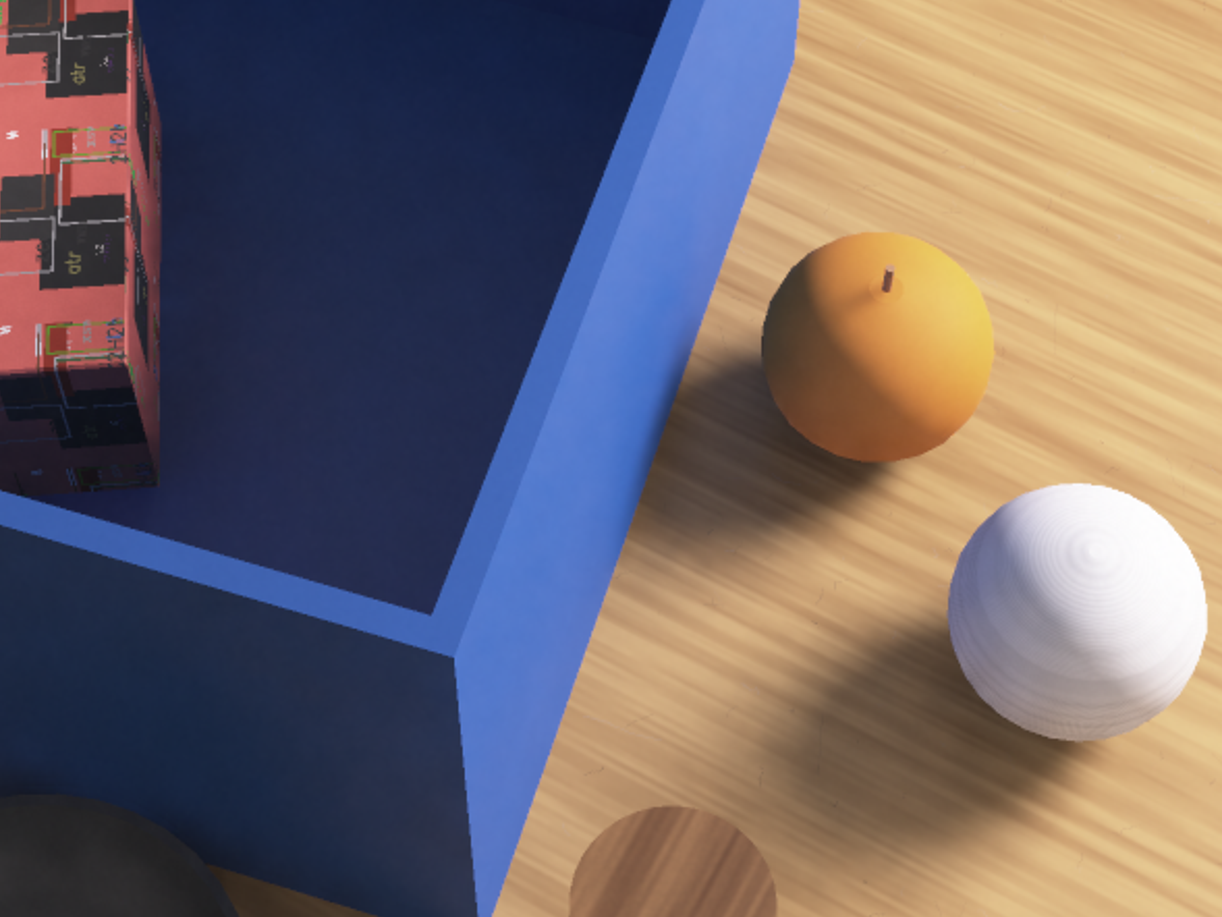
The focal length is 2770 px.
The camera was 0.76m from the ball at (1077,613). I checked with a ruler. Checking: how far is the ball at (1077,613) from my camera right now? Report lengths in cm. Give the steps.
Distance from the camera: about 76.0 cm (as stated)
So the depth is 76.0 cm.
